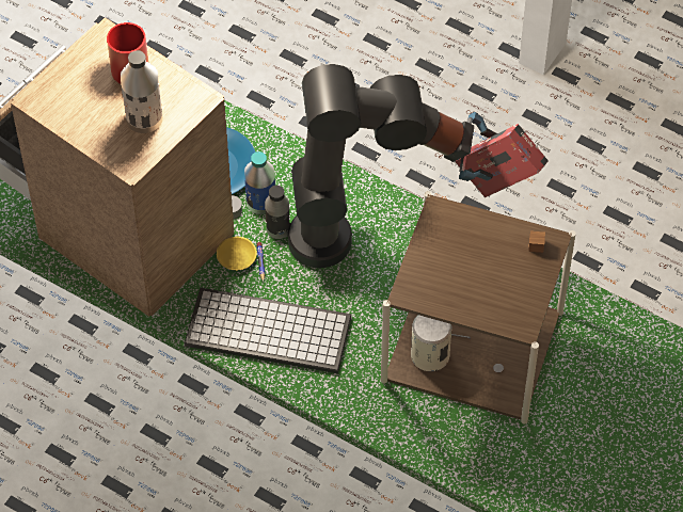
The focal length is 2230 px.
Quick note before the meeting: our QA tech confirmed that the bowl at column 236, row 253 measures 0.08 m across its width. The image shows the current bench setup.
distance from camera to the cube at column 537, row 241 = 4.28 m.
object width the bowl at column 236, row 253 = 0.08 m.
